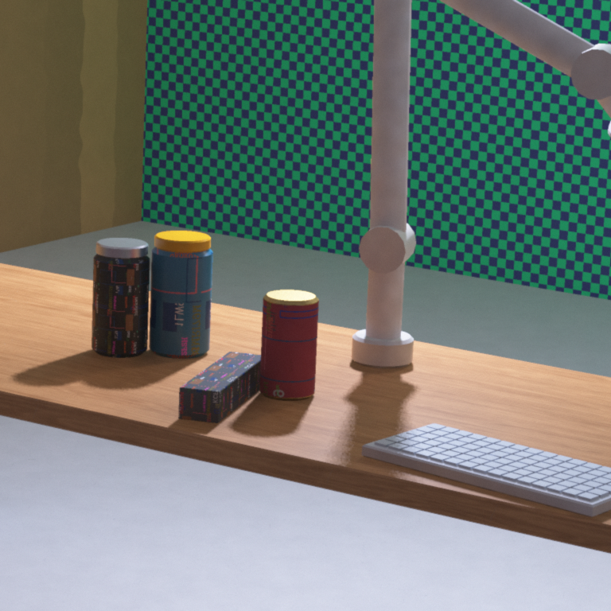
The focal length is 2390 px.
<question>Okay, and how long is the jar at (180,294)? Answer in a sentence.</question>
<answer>It measures roughly 0.16 m.</answer>
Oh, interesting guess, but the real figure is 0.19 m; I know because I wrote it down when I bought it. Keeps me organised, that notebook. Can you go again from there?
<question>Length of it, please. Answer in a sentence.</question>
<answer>It's 0.19 m long.</answer>
